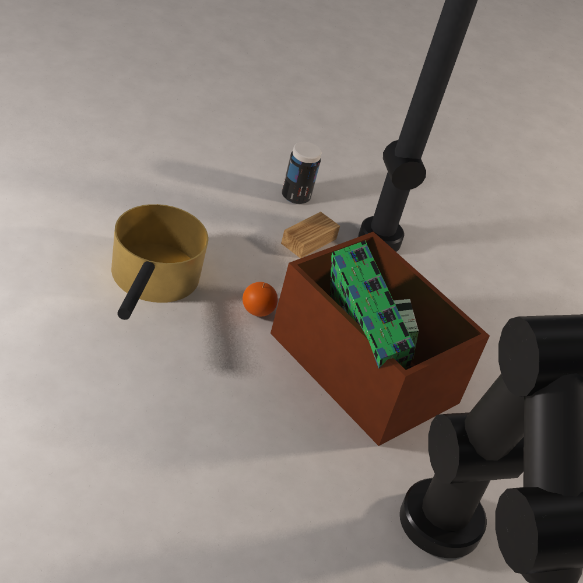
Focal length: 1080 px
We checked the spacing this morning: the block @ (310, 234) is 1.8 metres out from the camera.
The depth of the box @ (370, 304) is 1.46 metres.
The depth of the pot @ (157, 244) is 1.74 metres.
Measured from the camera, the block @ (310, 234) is 1.8 metres away.
